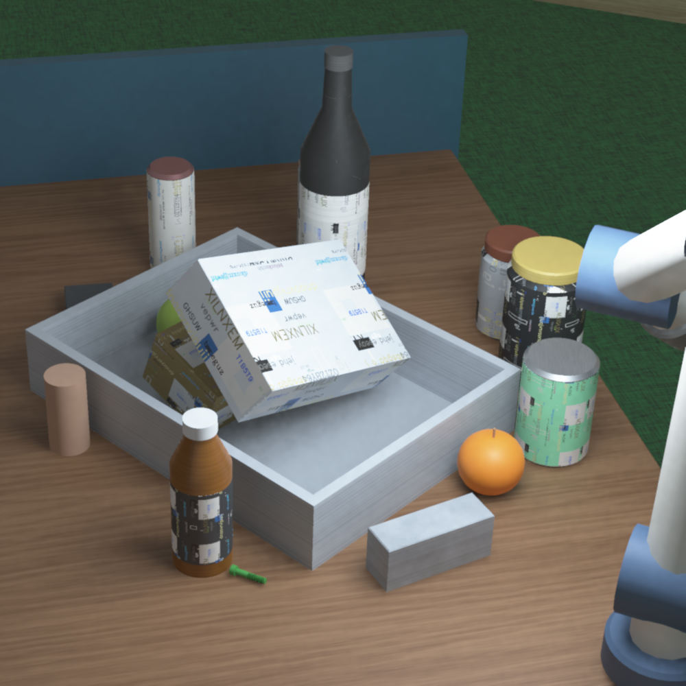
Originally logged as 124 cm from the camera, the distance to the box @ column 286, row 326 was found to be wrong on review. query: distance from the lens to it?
153 cm from the camera.

